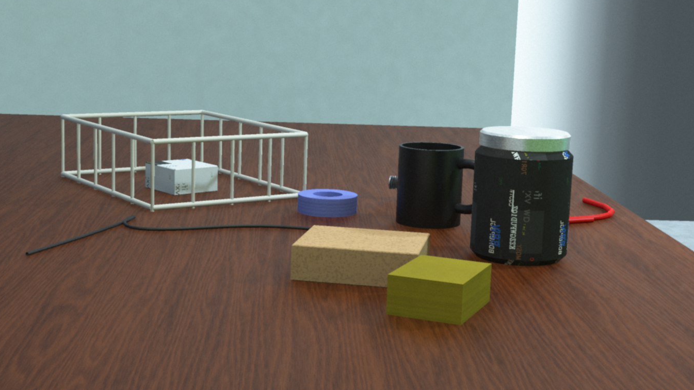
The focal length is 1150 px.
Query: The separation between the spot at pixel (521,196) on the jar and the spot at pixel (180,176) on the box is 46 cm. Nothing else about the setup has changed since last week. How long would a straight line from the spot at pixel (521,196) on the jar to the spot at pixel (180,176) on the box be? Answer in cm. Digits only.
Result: 46
